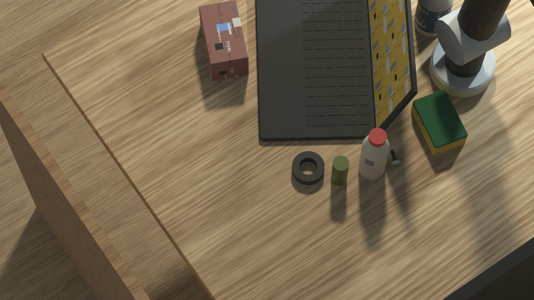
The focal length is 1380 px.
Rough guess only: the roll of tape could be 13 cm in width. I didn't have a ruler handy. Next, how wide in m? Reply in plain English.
Edge to edge, the roll of tape spans 0.06 m.
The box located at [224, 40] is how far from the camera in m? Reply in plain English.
The box located at [224, 40] is at a depth of 2.45 m.
